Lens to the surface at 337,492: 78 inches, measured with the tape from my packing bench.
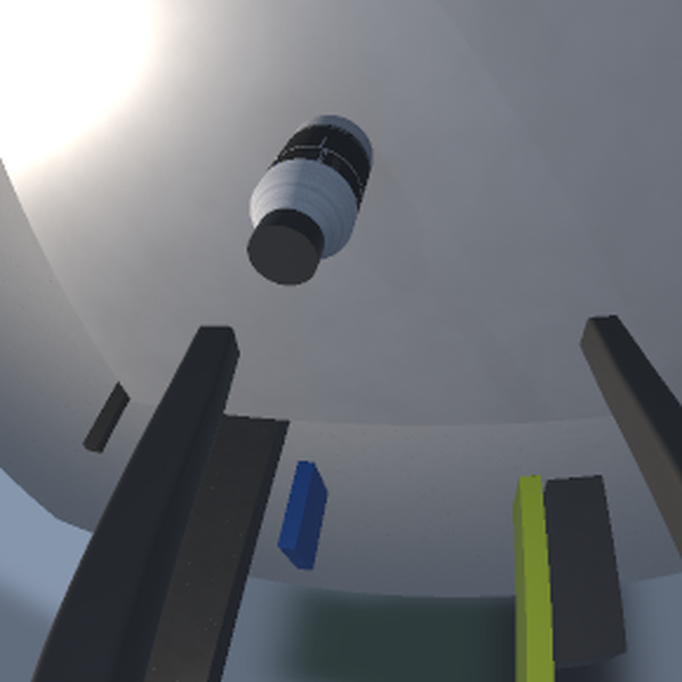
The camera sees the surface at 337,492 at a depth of 78 inches.
